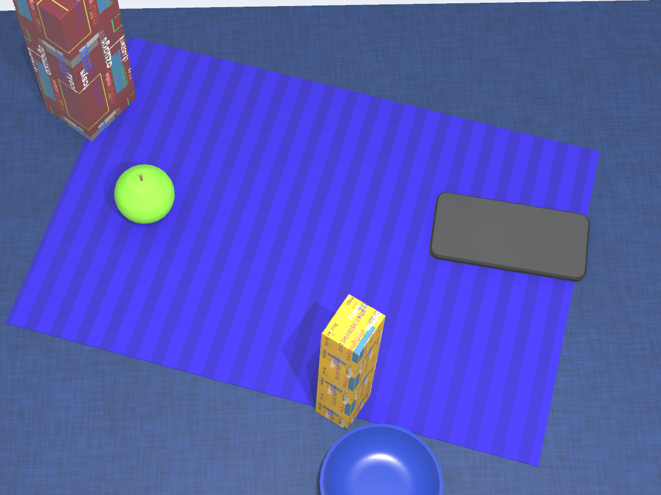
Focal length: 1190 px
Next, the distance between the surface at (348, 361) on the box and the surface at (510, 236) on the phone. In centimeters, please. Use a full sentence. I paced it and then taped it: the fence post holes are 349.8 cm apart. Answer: In the real scene, the surface at (348, 361) on the box and the surface at (510, 236) on the phone are separated by 31.2 cm, point to point.
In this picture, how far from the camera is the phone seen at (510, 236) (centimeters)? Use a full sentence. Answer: The z-distance from the camera to the phone seen at (510, 236) is 122.5 cm.
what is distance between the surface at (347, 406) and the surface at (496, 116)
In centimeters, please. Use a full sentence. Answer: From the surface at (347, 406) to the surface at (496, 116) it is 40.2 cm.
